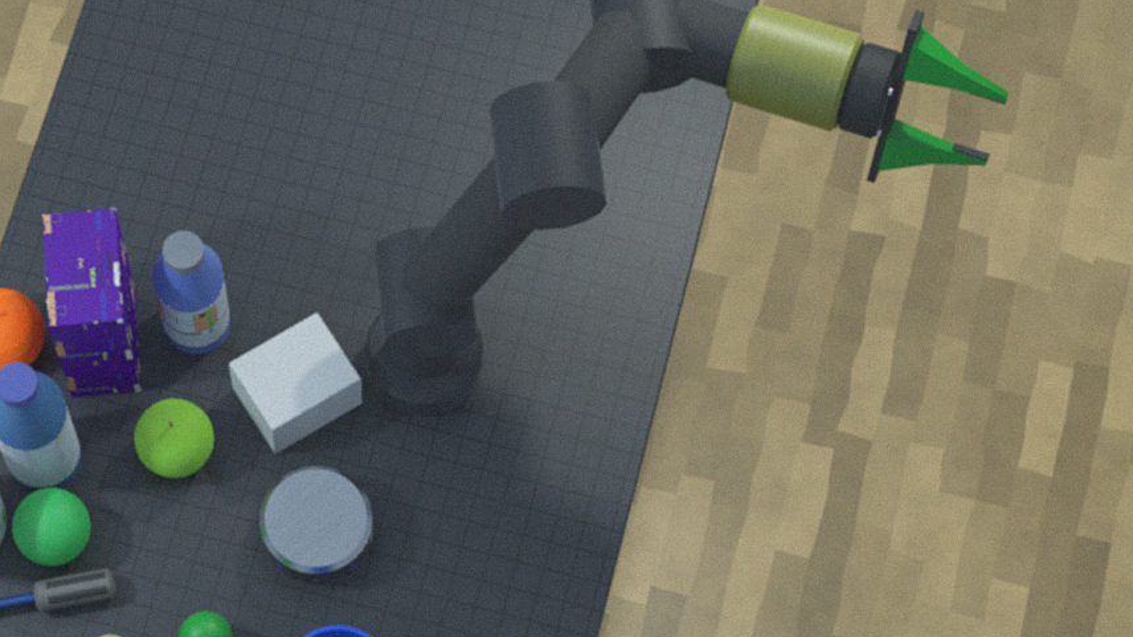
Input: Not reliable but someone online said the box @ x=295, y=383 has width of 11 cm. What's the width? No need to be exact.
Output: Approximately 8 cm
